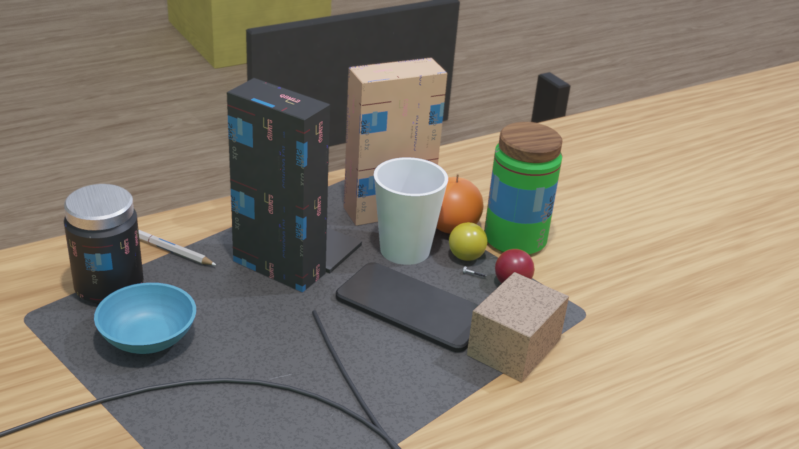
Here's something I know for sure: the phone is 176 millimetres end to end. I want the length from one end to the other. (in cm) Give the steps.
Actual size: about 17.6 cm (as stated)
There's nothing to calculate: the length is 17.6 cm.
